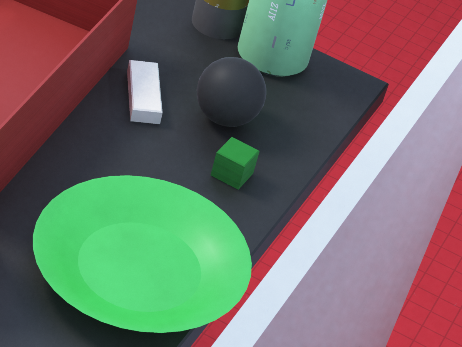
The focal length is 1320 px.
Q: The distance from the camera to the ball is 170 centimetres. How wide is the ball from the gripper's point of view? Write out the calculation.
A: Depth ~ 170.0 cm (from the question)
Edge pixels: (196, 91), (265, 91)
Apparent size = 265 - 196 = 69 px
True size = depth * apparent size / focal length = 170.0 * 69 / 1320 = 8.9 cm
